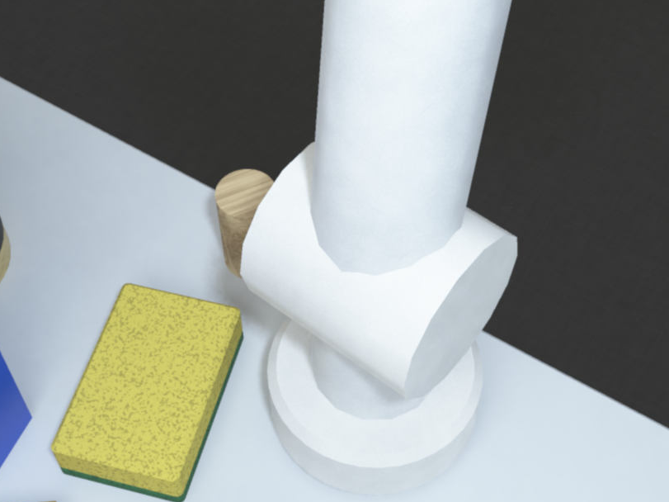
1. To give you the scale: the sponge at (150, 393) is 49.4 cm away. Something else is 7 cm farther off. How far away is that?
That comes to 56.4 cm.
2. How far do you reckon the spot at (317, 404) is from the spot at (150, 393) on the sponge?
Straight line: 7.3 cm.
